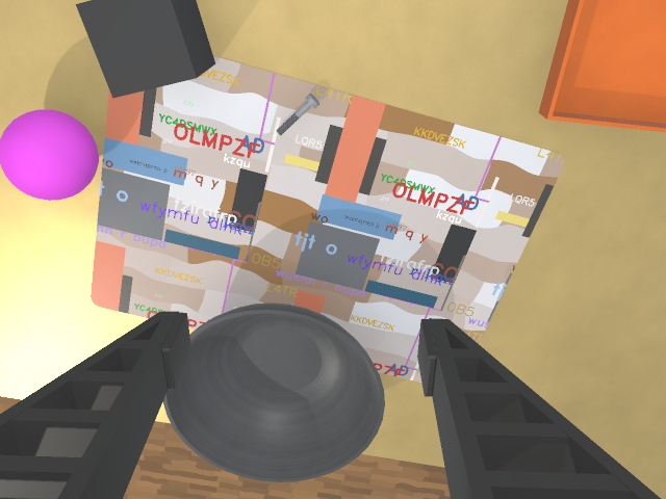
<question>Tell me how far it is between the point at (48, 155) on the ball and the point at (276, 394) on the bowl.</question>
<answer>Approx. 25.5cm</answer>
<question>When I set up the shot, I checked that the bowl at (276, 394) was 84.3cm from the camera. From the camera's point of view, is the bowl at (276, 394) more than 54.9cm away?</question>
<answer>Yes</answer>
